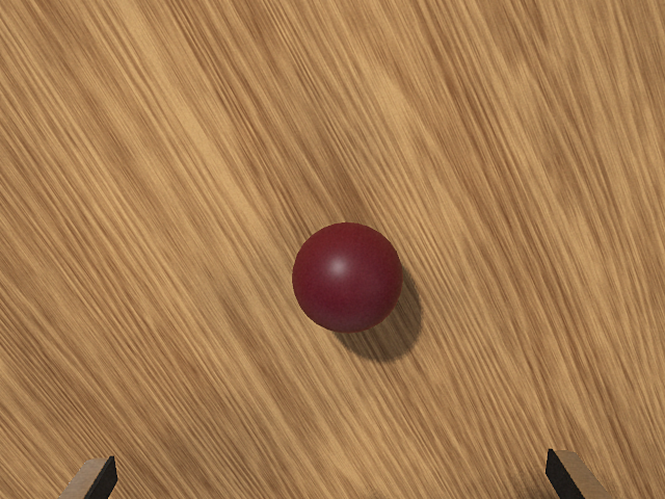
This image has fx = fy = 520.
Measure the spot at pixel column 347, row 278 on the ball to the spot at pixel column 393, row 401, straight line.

Roughly 92 millimeters.

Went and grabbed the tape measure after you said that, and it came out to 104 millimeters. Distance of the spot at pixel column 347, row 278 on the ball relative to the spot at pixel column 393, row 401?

104 millimeters.

